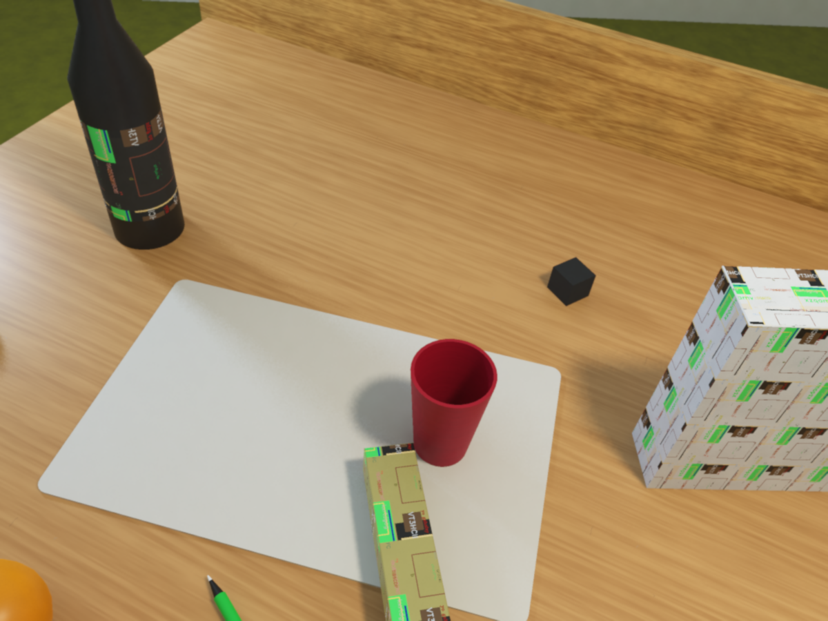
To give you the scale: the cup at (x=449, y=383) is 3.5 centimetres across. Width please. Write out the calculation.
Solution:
True size ≈ 3.5 cm, as given
No estimate is needed, so the answer is 3.5 cm.
